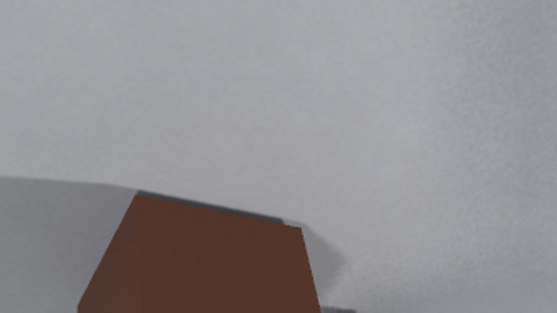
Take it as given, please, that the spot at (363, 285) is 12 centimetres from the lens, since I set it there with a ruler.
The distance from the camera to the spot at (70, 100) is 9 centimetres.
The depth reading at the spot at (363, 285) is 12 centimetres.
